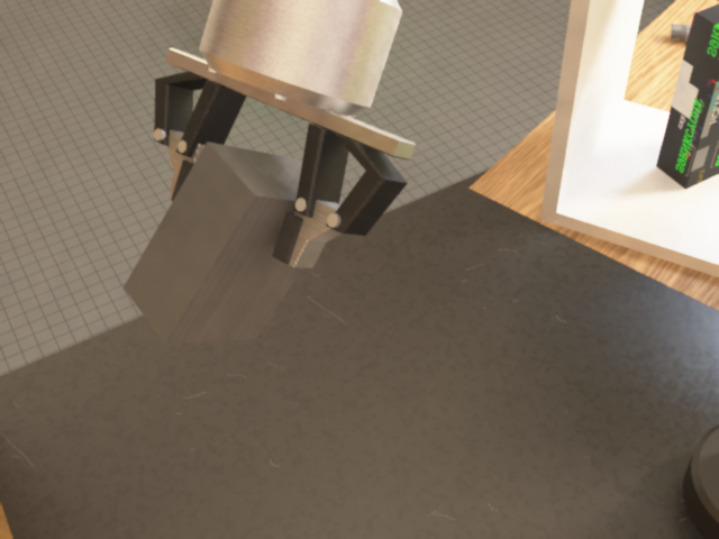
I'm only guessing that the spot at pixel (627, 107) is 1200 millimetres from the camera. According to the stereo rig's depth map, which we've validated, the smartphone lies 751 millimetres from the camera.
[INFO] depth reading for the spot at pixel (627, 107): 930 millimetres
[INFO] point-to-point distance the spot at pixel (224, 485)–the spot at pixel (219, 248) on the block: 389 millimetres
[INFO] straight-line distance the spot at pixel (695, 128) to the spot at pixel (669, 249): 108 millimetres
